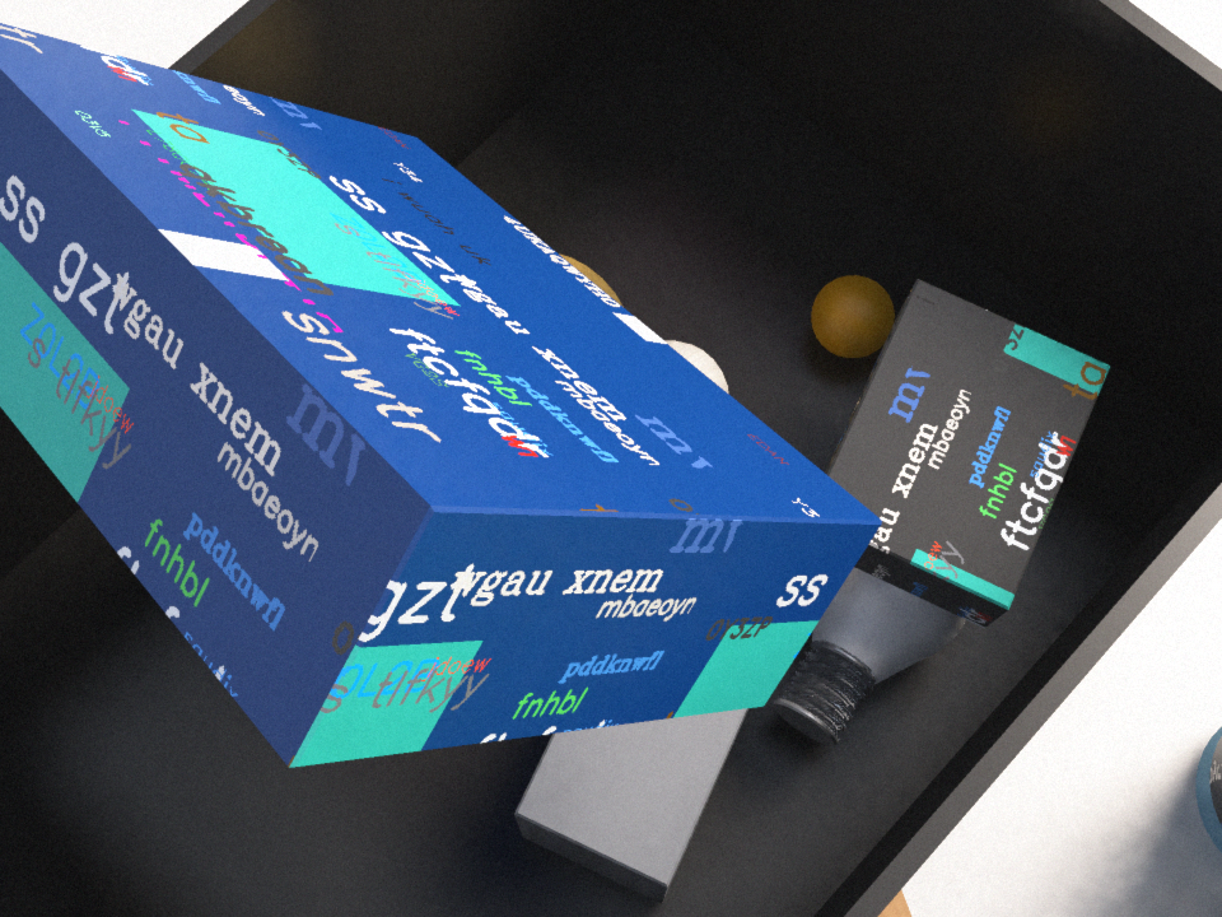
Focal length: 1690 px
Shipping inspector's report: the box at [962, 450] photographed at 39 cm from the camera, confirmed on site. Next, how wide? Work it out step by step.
Distance from the camera = 39.0 cm (as stated)
Edges: (854, 409), (1053, 499)
Size in pixels = √((1053 - 854)² + (499 - 409)²) = 218 px
Physical size = distance from the camera × size in pixels / focal length = 39.0 × 218 / 1690 = 5.0 cm
